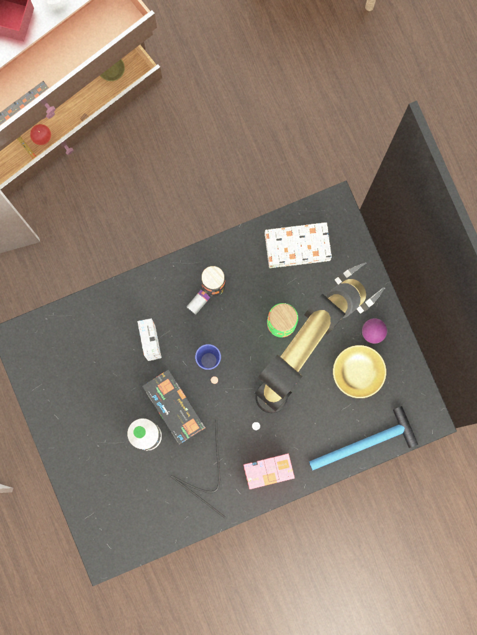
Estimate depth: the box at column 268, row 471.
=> 3.49 m
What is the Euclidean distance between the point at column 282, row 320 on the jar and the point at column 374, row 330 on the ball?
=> 0.26 m
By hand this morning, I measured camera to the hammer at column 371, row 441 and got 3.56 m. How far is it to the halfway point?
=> 1.78 m
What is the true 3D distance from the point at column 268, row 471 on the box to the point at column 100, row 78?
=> 1.6 m
